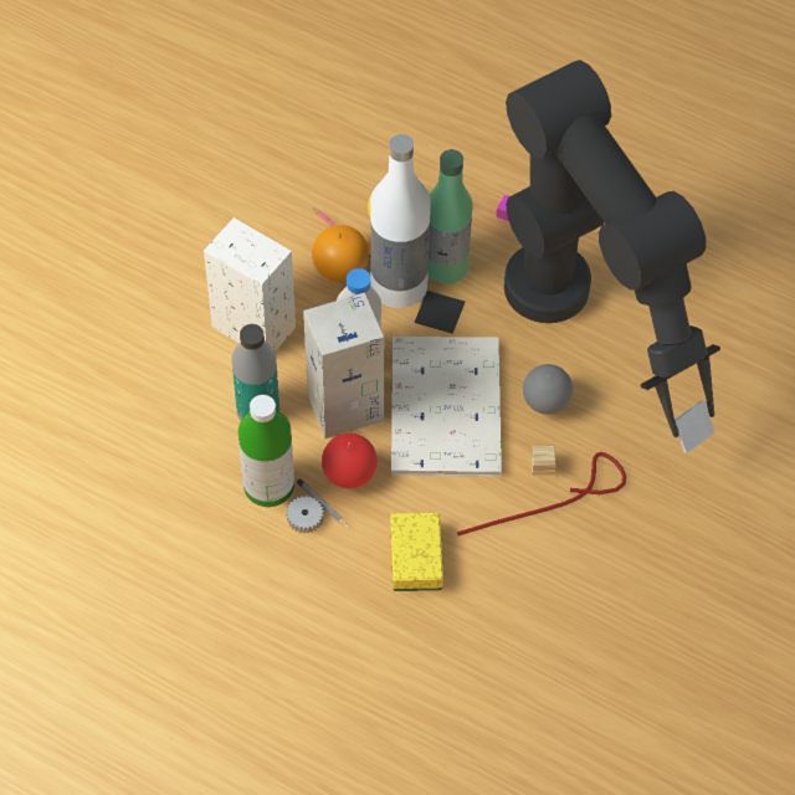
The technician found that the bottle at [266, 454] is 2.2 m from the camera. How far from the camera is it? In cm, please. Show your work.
Depth ≈ 220.0 cm, as given
So the depth is 220.0 cm.
